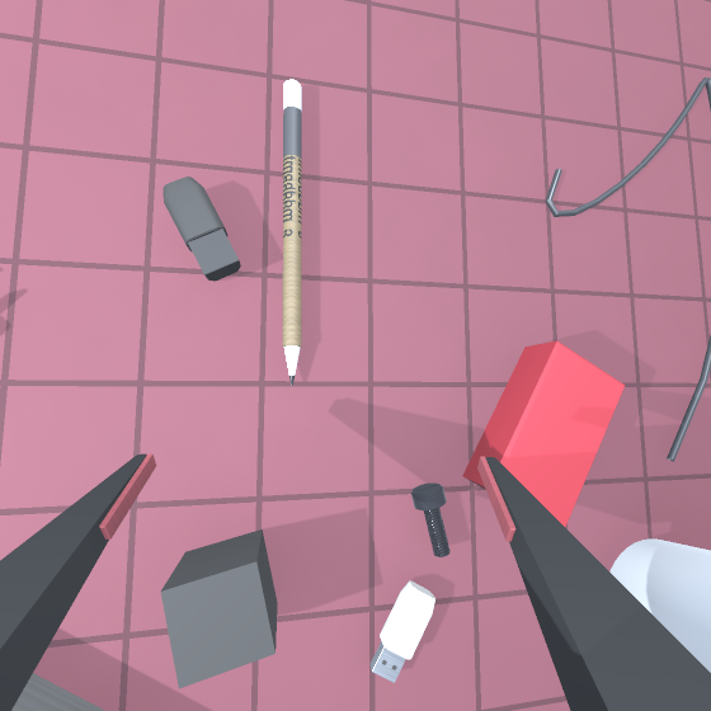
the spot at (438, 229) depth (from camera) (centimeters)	20
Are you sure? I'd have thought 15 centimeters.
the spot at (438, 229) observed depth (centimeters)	20
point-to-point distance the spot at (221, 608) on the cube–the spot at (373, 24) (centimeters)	28
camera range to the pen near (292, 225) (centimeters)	17
